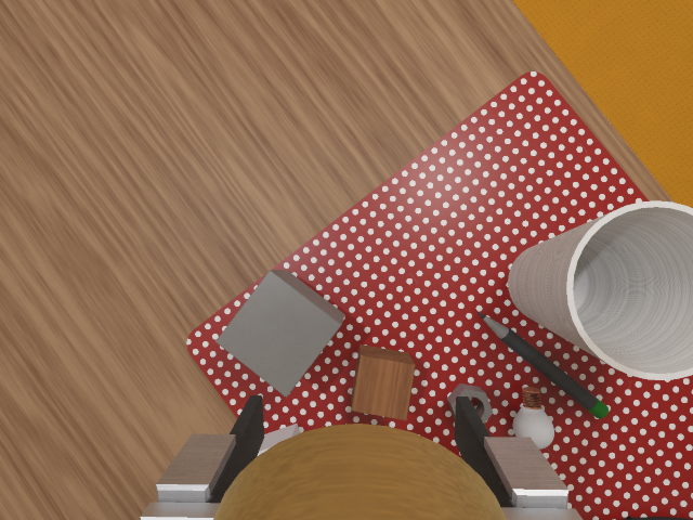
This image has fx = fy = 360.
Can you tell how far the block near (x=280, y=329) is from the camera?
8.7 inches.
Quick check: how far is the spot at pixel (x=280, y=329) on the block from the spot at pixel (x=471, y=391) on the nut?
5.6 inches.
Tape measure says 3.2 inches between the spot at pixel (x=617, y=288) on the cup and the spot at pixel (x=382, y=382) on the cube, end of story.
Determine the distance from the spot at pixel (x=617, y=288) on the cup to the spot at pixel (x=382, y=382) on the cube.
3.2 inches.
